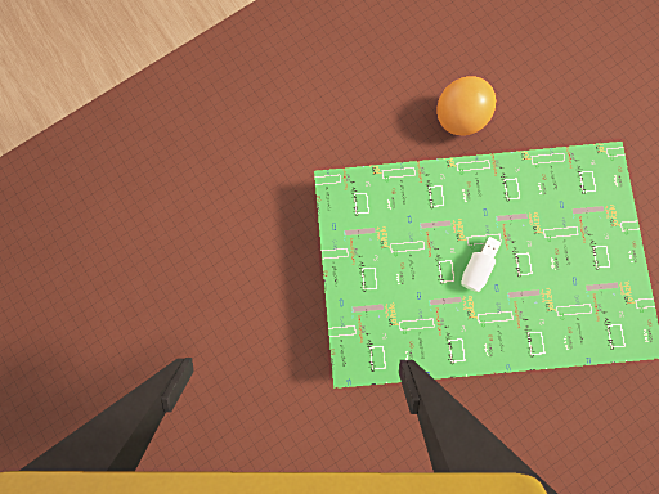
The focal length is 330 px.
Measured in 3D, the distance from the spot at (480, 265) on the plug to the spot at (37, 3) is 1931 mm.
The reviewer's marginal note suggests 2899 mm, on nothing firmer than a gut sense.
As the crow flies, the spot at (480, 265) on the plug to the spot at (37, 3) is 1931 mm.
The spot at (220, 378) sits 245 mm from the camera.
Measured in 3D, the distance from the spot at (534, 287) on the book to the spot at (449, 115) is 130 mm.
